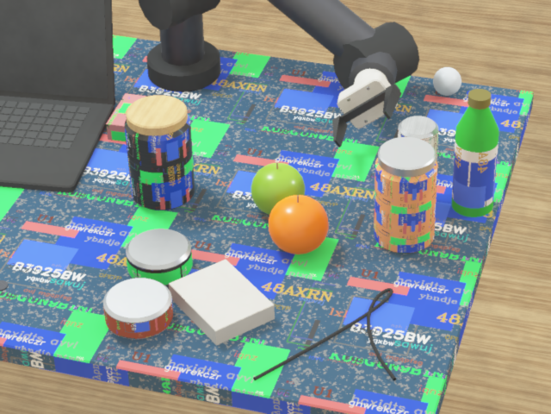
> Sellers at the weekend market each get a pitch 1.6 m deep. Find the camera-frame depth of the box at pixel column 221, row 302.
Roughly 1.85 m from the viewpoint.
